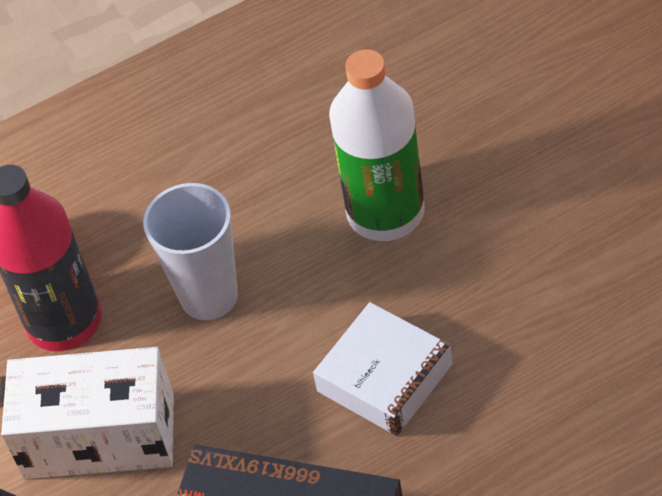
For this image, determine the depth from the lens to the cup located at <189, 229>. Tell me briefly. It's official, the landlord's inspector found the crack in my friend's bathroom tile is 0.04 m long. Depth: 1.54 m.
